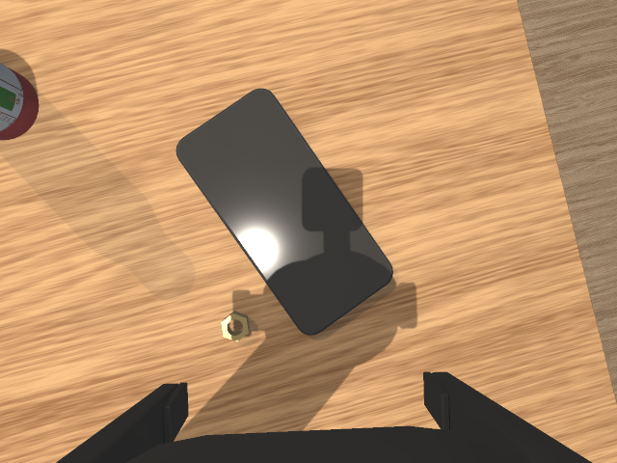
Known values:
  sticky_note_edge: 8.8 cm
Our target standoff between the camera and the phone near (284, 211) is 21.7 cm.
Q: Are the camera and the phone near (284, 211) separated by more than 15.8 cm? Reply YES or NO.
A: YES
